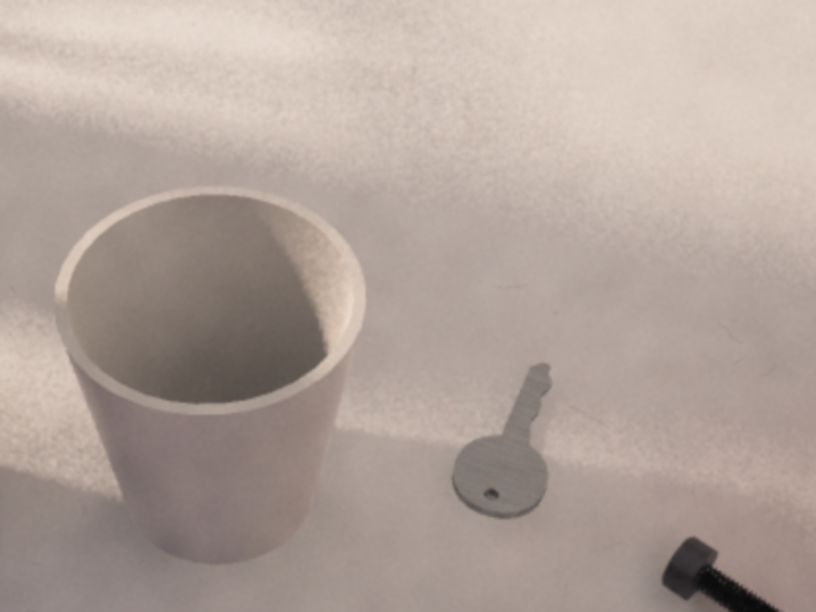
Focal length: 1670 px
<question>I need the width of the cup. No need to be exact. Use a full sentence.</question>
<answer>Measured across, the cup comes to 7cm.</answer>
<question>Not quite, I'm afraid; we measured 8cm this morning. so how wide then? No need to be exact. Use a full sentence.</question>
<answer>The physical width of the cup comes out to 8cm.</answer>
